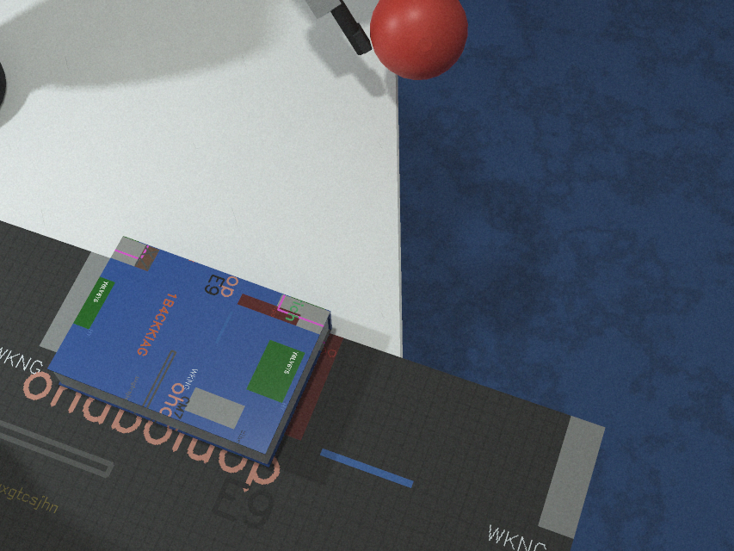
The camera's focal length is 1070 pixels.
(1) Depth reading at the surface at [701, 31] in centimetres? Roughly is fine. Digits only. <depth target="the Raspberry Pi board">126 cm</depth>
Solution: 195
